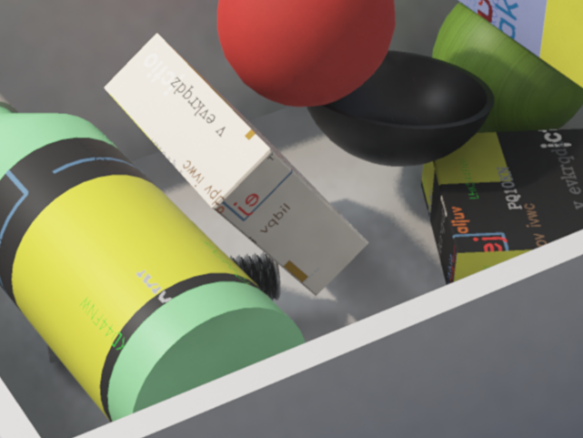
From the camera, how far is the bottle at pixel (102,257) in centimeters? around 53.2 centimeters
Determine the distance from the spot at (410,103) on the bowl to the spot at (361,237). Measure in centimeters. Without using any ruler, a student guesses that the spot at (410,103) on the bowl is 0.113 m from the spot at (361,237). around 11.1 centimeters
